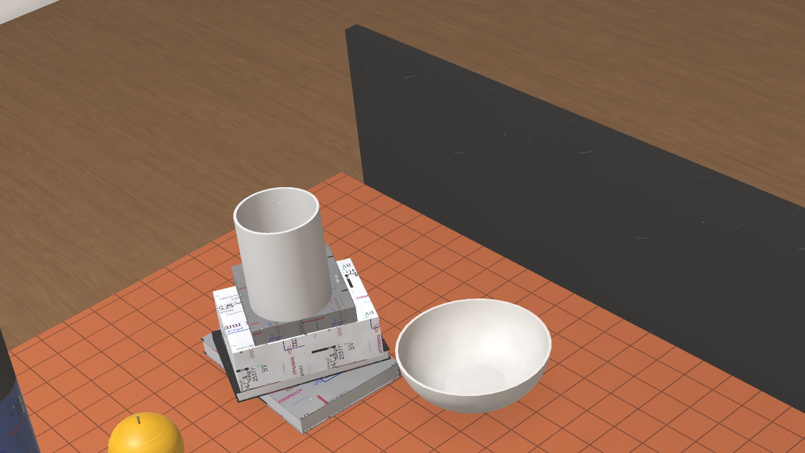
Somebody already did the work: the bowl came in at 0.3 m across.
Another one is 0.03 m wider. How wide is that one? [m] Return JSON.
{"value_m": 0.33}

